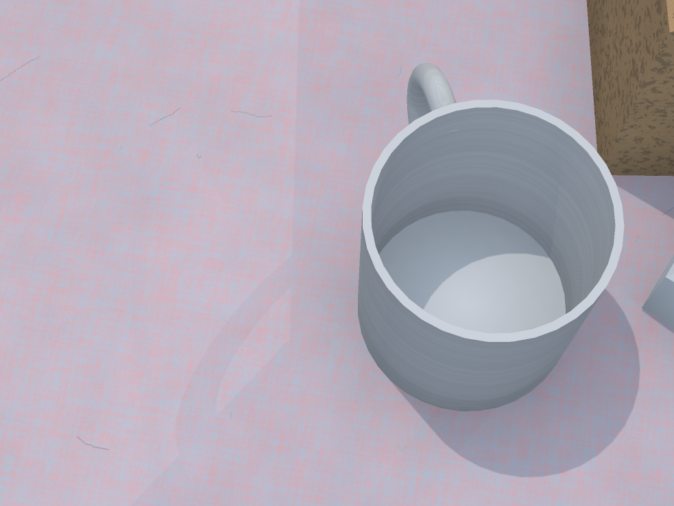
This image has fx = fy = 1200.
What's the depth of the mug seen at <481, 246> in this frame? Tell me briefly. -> I'd estimate 51.1 centimeters.
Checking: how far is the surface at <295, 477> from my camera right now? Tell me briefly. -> The depth is 48.1 centimeters.
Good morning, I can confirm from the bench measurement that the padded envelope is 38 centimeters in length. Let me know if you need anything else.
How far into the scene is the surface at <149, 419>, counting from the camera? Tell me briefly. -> 48.9 centimeters or so.
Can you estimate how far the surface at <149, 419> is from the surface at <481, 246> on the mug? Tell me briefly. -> approx 15.6 centimeters
